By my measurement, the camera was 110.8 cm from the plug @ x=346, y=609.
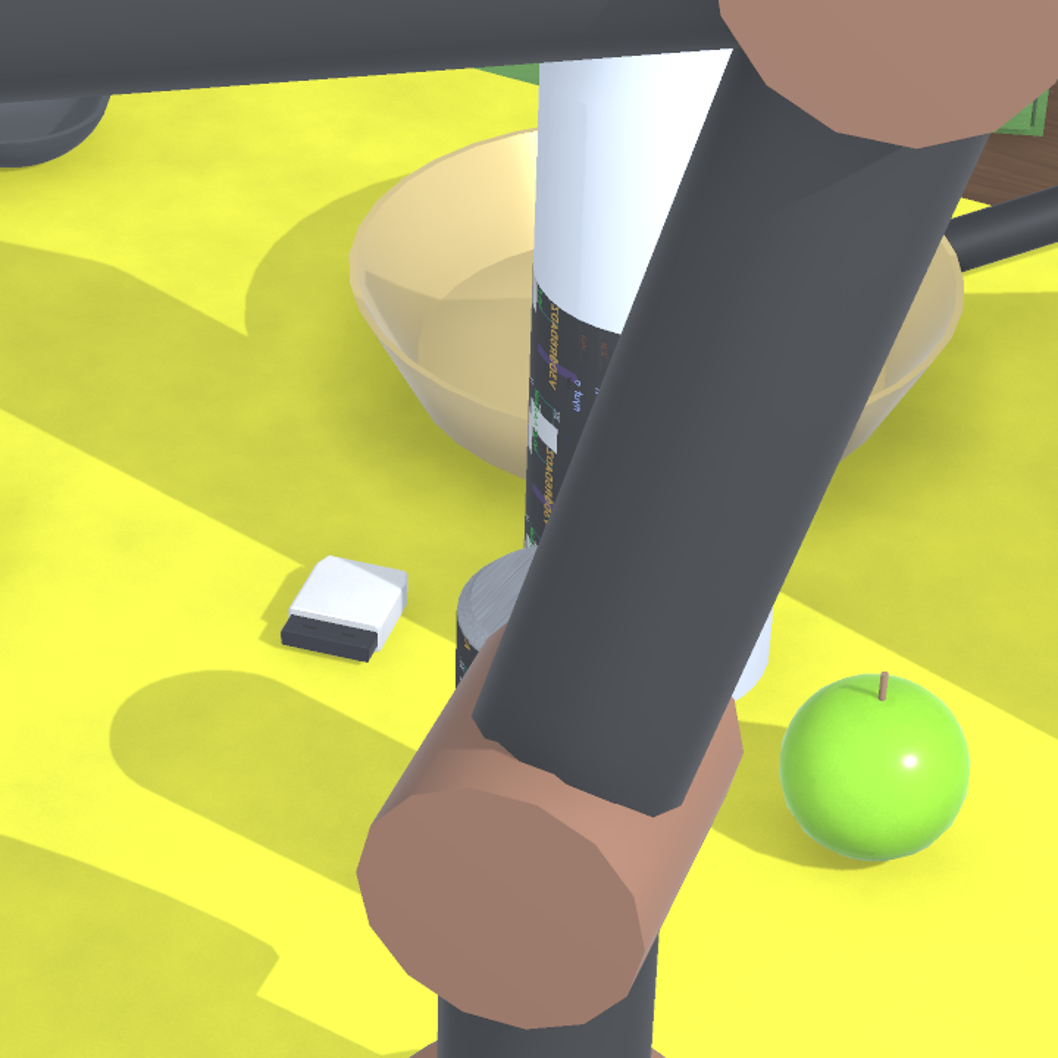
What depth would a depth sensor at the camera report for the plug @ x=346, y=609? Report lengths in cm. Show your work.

Distance from the camera ≈ 110.8 cm (from the question)
There's nothing to calculate: the depth is 110.8 cm.
